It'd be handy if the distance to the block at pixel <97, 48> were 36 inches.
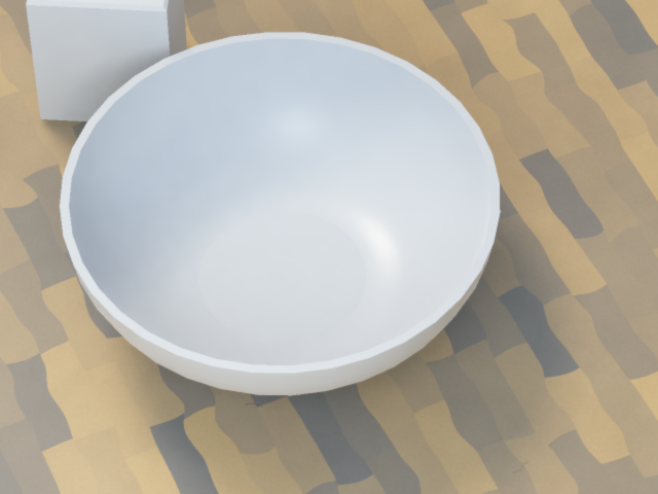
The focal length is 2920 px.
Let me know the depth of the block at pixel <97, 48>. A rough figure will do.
~40 inches.
